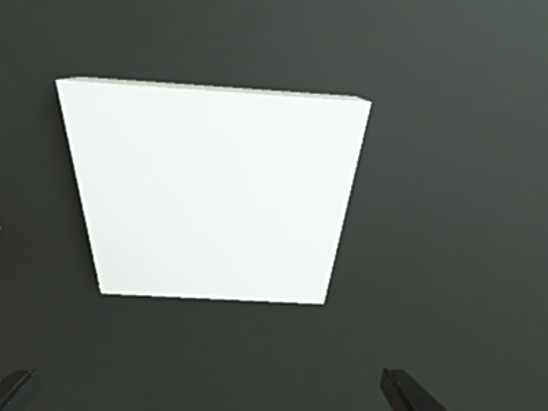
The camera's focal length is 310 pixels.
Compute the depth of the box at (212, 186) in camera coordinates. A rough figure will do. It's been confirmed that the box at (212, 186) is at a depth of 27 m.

I think there's been a mix-up: it looks like 27 centimeters, not 27 m.

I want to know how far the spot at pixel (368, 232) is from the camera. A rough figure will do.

35 centimeters

